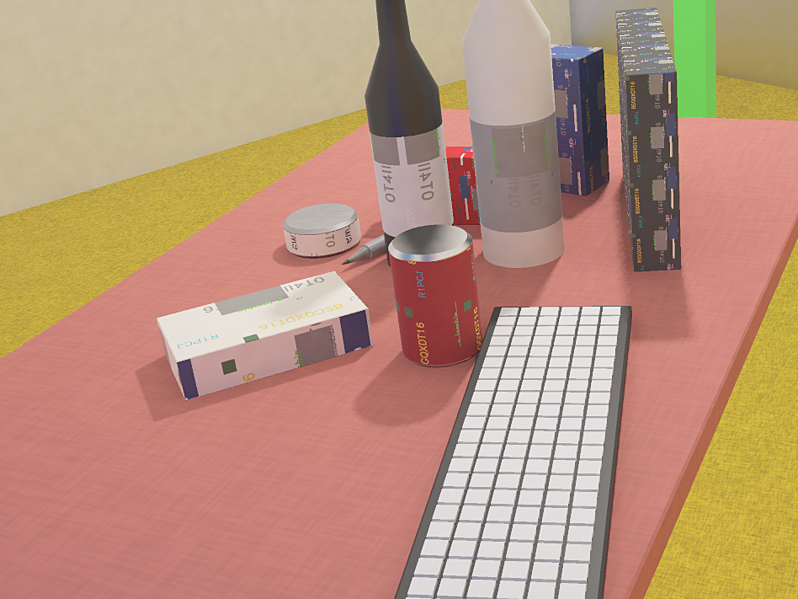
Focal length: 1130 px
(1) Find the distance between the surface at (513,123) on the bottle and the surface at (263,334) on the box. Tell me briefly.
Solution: About 32.1 centimetres, straight-line.
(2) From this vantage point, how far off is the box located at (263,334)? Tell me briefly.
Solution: 100.9 centimetres.
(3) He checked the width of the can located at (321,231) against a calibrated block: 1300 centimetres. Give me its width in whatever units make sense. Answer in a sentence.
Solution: 1300 centimetres can't be right. It looks like about 8.3 centimetres.
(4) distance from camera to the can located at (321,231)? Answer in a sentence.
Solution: I'd say 123.9 centimetres.
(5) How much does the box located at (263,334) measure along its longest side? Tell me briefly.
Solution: close to 18.2 centimetres
